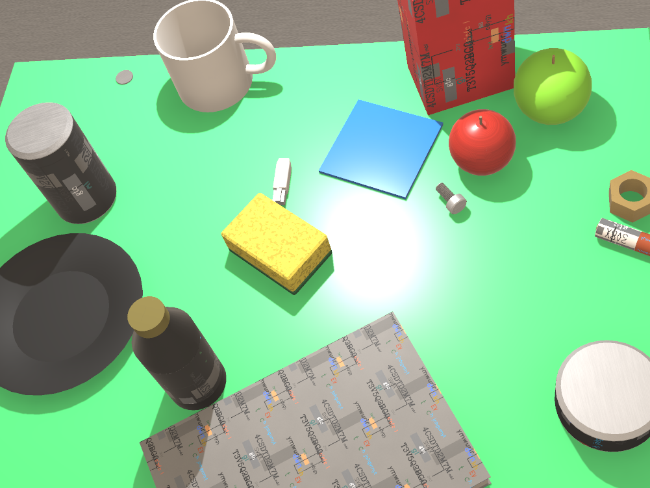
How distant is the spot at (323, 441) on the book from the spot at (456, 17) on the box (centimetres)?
39.4
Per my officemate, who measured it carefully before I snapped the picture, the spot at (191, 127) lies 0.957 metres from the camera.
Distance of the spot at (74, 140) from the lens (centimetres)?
83.9
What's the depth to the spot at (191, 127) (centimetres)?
95.7
